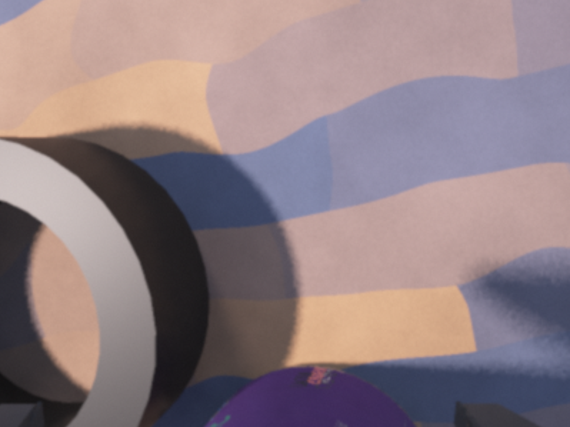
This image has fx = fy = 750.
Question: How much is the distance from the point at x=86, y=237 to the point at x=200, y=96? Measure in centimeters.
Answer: 6.4 cm

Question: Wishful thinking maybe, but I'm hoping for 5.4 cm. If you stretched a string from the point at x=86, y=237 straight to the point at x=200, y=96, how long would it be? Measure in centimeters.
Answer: 6.4 cm

